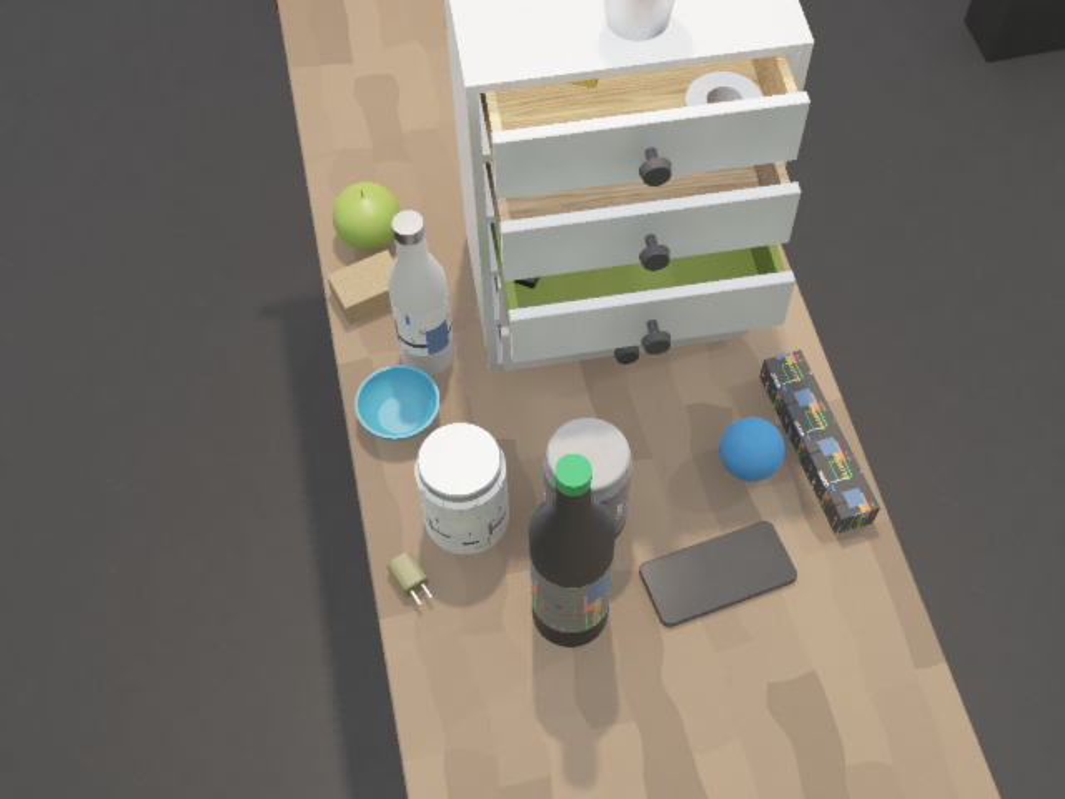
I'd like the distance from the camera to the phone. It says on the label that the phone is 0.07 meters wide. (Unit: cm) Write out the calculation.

Real size = 7.0 cm (from the question)
Edges: (706, 541), (730, 605)
Size in the image = sqrt((730 - 706)^2 + (605 - 541)^2) = 68 px
Focal length ≈ 1300 px
Distance = focal length * real size / size in the image = 1300 * 7.0 / 68 = 133.8 cm
